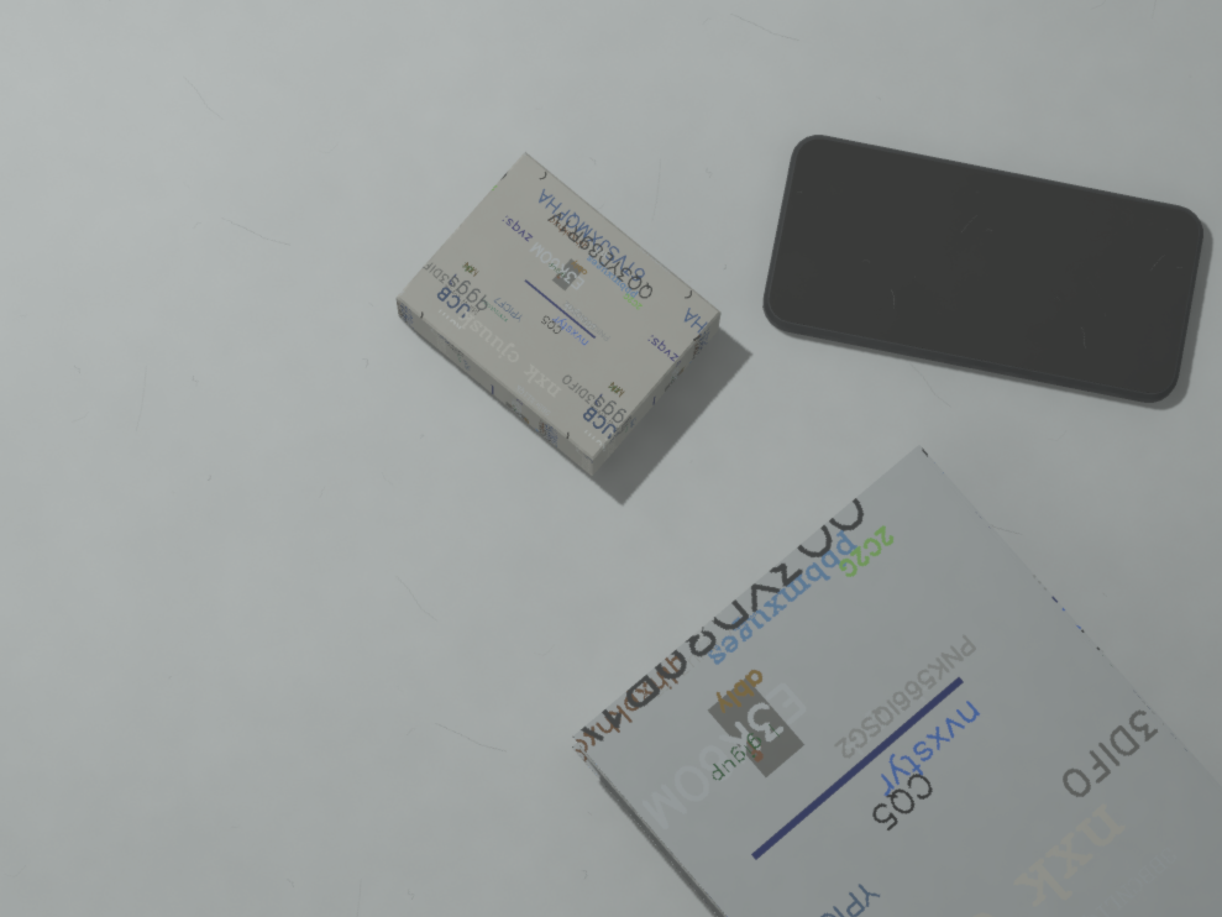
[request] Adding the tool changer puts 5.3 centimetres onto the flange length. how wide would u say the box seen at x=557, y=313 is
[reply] 9 centimetres
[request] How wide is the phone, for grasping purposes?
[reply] 7 centimetres
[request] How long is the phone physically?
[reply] 15 centimetres
